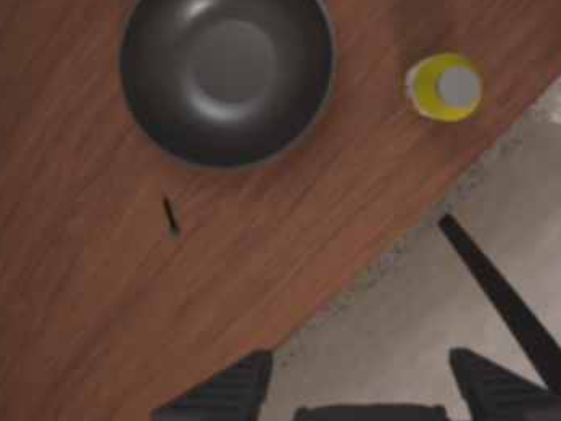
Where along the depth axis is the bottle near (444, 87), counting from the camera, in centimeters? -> 32.3 centimeters
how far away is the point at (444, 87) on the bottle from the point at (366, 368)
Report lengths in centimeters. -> 75.9 centimeters
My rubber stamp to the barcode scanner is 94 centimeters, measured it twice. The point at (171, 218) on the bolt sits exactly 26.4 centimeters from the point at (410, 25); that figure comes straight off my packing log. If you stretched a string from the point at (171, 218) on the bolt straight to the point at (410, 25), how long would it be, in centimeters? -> 26.4 centimeters
